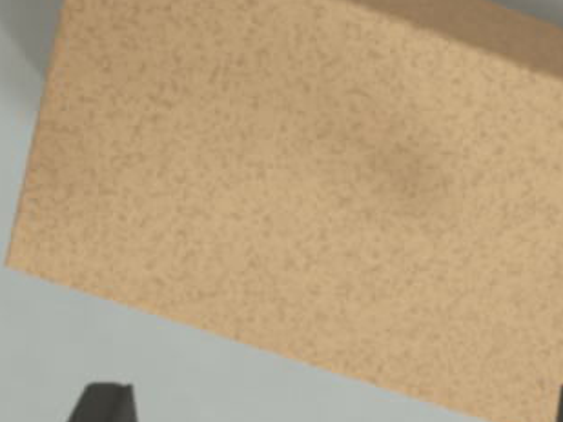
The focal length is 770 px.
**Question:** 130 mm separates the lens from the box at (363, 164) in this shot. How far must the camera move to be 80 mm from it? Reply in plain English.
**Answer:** That would be 50 mm.

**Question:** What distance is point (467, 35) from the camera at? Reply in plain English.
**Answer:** Measured from the camera, point (467, 35) is 124 mm away.

